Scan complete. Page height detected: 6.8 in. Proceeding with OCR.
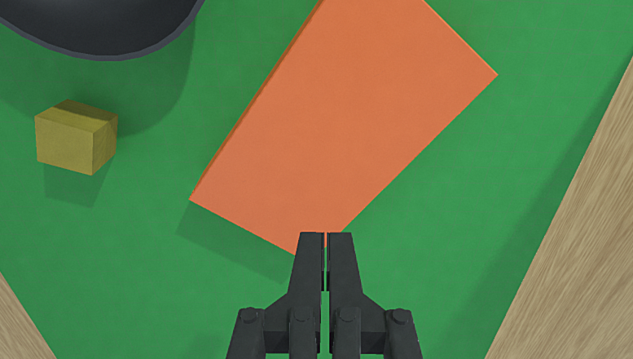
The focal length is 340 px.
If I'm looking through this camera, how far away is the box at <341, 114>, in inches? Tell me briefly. It's 8.2 in away.
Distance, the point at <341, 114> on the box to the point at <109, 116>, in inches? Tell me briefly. Somewhere around 6.4 in.
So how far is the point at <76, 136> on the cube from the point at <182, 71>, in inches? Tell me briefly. They're about 3.1 in apart.
